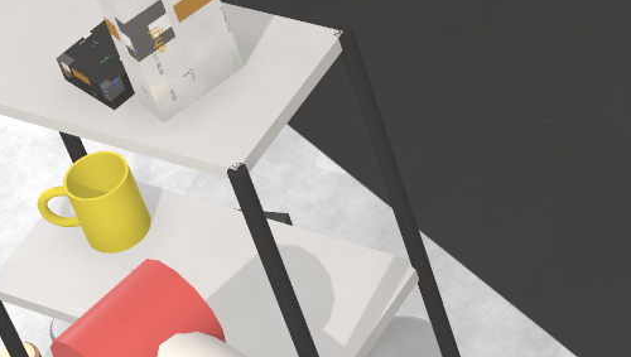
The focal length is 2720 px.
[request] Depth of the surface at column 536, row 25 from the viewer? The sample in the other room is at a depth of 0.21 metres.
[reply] 4.66 metres.
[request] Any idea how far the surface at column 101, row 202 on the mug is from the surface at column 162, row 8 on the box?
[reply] 0.41 metres.
